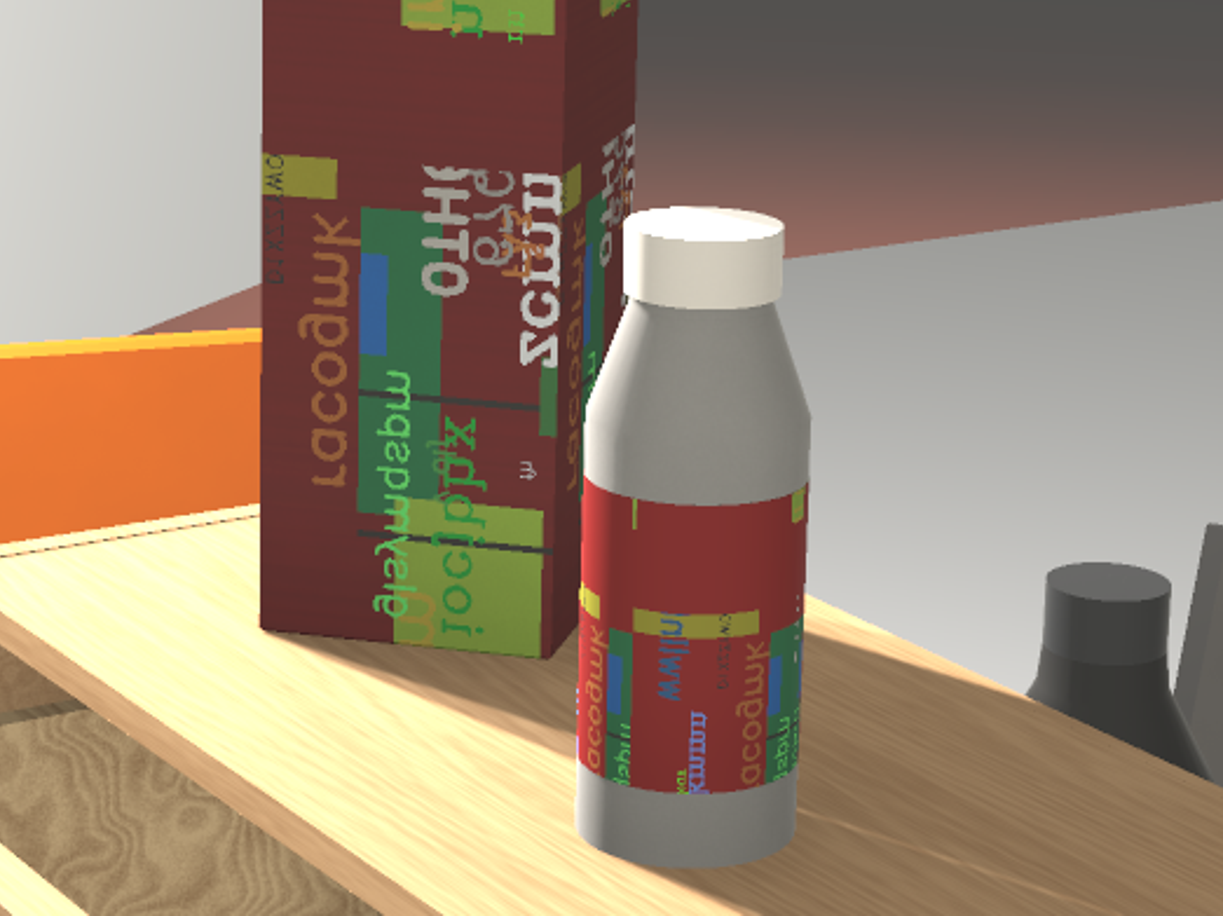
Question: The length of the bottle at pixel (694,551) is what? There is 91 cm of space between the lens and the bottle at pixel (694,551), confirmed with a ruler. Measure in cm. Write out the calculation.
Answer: Depth = 91.0 cm, as given
Edge pixels: (683, 868), (705, 207)
Apparent span = sqrt((705 - 683)**2 + (868 - 207)**2) = 661 px
Focal length ~ 3450 px
True span = depth * apparent span / focal length = 91.0 * 661 / 3450 = 17.4 cm
